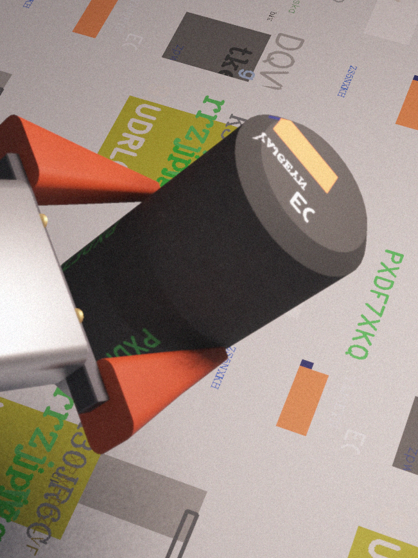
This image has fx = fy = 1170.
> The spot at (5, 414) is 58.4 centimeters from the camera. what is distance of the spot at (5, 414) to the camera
58.4 centimeters
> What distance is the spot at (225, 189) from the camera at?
Approx. 38 centimeters
